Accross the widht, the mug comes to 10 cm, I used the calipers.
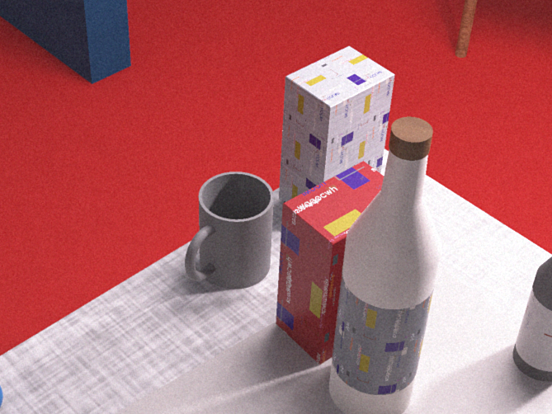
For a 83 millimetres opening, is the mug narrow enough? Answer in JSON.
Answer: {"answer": false}
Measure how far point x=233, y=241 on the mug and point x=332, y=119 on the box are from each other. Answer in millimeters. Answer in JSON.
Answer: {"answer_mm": 213}
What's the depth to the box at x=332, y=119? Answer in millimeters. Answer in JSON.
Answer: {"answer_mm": 1385}
